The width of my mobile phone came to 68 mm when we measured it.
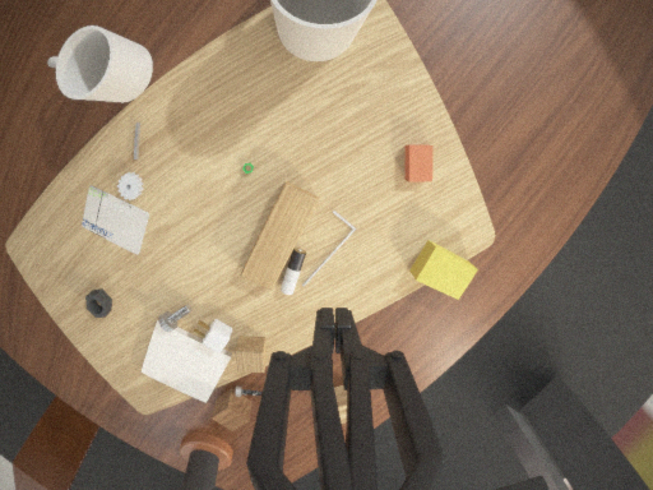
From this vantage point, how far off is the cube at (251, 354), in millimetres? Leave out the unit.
349
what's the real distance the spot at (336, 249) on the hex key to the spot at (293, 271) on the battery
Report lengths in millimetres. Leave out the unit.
50
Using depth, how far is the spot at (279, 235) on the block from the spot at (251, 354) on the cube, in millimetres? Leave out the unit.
142
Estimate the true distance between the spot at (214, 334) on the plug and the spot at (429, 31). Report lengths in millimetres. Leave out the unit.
400
